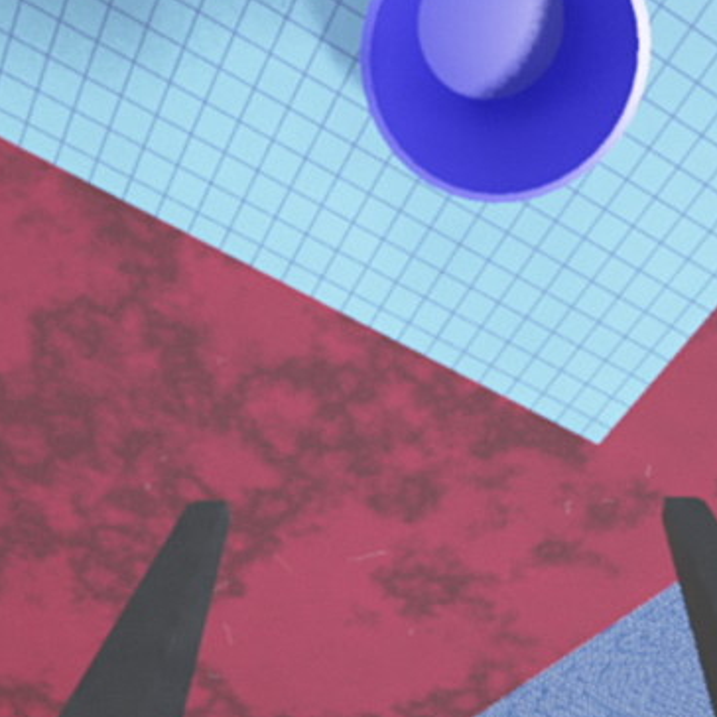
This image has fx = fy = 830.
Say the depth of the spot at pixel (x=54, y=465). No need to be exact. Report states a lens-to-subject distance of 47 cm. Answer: 47 cm
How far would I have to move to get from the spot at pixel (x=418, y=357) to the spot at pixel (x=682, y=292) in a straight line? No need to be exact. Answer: Around 13 cm
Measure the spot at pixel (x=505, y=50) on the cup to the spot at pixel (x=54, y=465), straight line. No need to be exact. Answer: Around 32 cm
